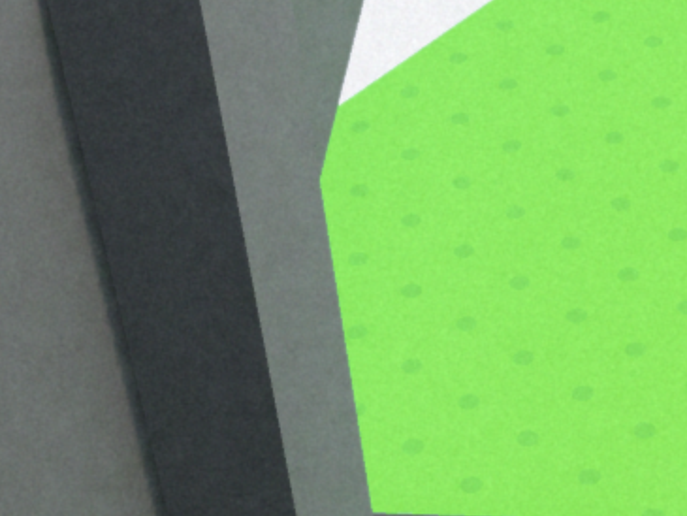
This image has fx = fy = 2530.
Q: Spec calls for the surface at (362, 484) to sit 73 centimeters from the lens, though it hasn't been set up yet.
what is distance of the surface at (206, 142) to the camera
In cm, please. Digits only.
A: 41.6
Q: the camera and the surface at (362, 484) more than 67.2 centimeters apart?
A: No
